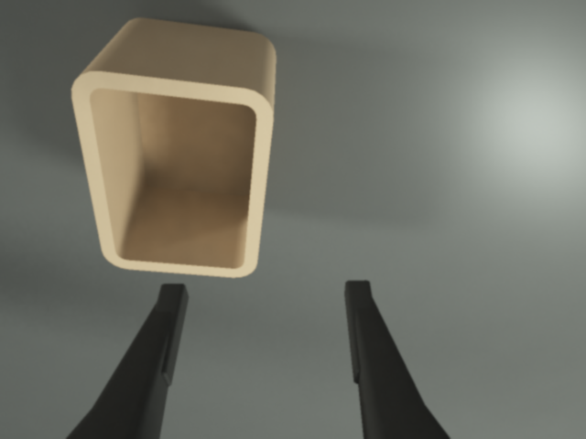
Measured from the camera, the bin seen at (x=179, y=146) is 9.1 in away.
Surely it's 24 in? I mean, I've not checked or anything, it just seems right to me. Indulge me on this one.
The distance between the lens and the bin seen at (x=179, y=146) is 9.1 in.
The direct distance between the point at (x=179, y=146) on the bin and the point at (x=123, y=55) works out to 2.9 in.
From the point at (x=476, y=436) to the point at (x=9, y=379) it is 17.4 in.
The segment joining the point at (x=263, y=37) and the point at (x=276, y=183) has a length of 3.2 in.
